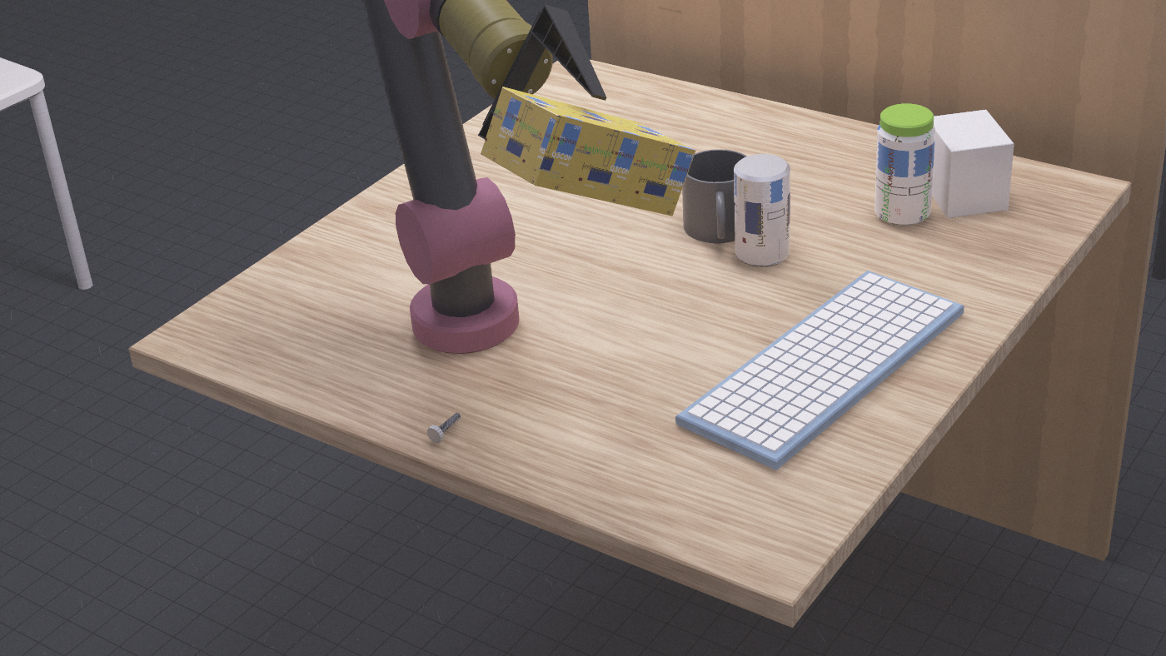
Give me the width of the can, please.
6 cm
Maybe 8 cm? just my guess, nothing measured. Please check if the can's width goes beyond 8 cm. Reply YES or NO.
NO
